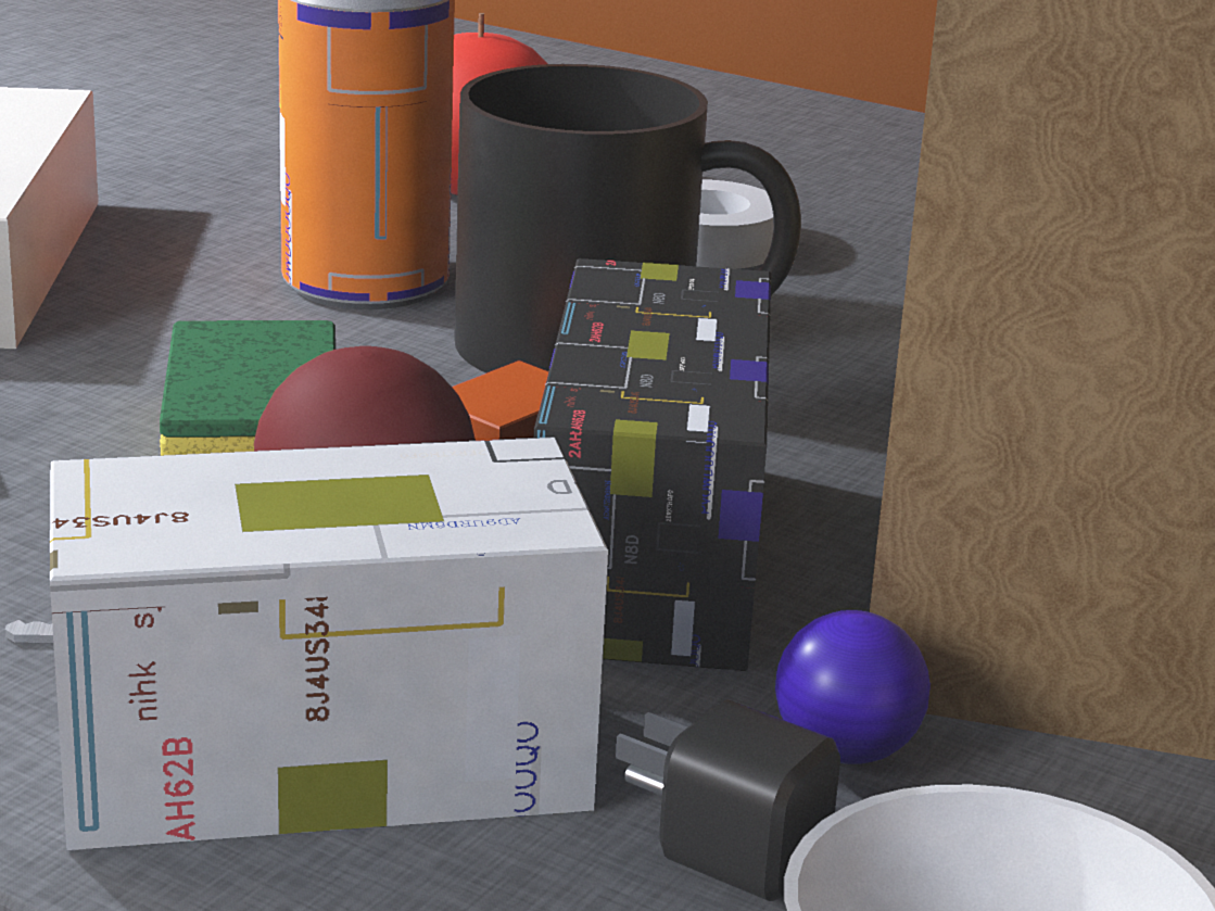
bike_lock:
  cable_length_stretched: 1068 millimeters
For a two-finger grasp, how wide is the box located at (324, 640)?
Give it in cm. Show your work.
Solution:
Depth: about 54.1 cm
Edge pixels: (54, 656), (603, 628)
Size in pixels = sqrt((603 - 54)^2 + (656 - 628)^2) = 550 px
Focal length: about 2290 px
Physical size = depth * size in pixels / focal length = 54.1 * 550 / 2290 = 13.0 cm
